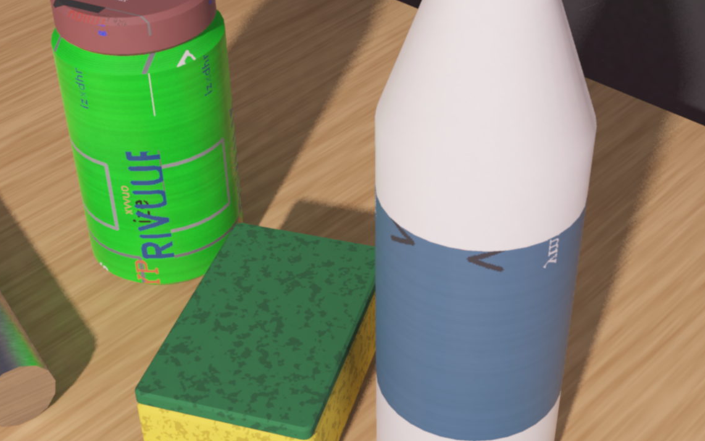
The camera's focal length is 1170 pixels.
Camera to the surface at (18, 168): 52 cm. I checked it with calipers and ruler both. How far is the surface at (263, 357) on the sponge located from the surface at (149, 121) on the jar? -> 9.3 cm.
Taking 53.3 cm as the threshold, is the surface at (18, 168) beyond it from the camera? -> No.
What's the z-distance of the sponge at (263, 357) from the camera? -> 37.4 cm.
